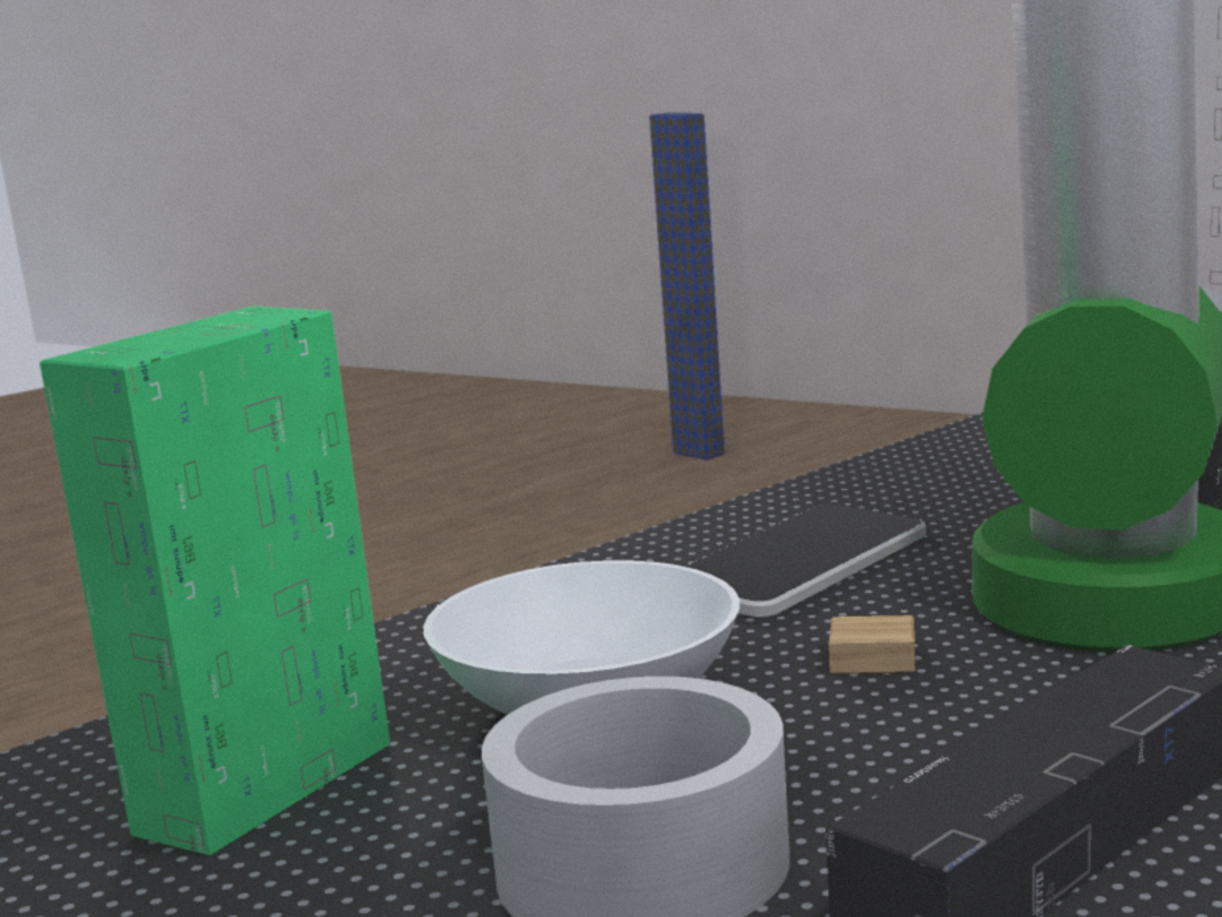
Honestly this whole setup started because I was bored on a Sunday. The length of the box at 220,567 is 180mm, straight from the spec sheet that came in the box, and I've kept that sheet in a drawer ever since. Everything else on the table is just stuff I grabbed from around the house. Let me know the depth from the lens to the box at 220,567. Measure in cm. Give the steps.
Real span = 18.0 cm, as given
Edge pixels: (182, 325), (277, 814)
Span in pixels = sqrt((277 - 182)^2 + (814 - 325)^2) = 498 px
Focal length ≈ 1700 px
Distance = focal length * real span / span in pixels = 1700 * 18.0 / 498 = 61.4 cm
